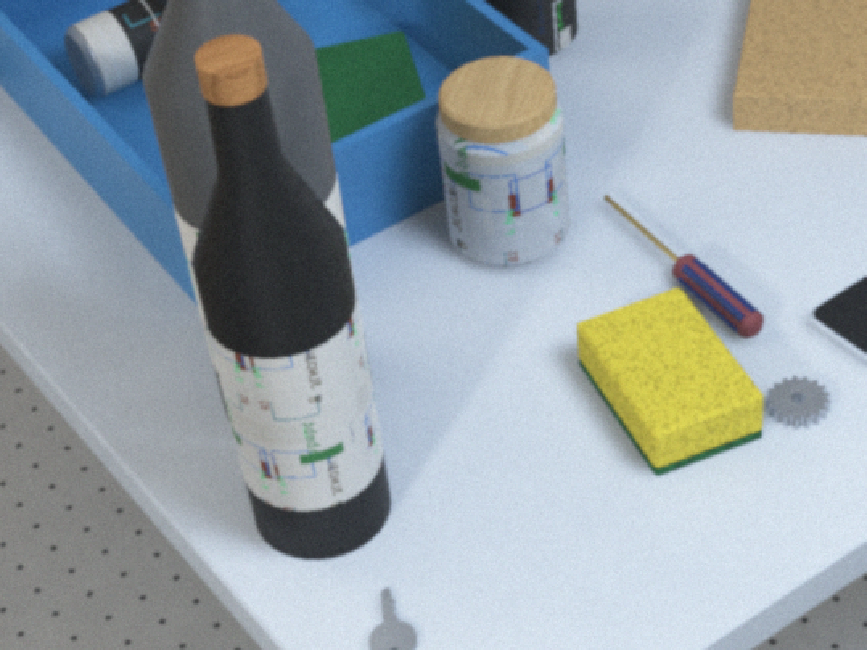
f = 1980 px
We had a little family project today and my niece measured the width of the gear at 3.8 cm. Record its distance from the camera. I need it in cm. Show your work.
Real size = 3.8 cm (your figure)
Opposite edges: (768, 403), (829, 403)
Size in pixels = 829 - 768 = 61 px
Distance = focal length × real size / size in pixels = 1980 × 3.8 / 61 = 123.3 cm
